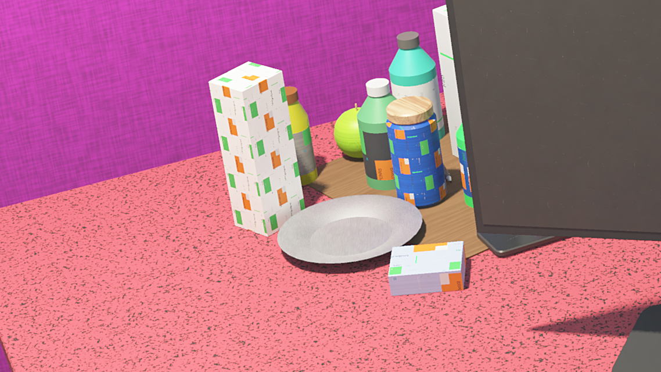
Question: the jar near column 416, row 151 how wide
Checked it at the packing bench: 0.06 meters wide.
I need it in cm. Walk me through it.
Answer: Actual span = 6.0 cm (as stated)
There's nothing to calculate: the width is 6.0 cm.
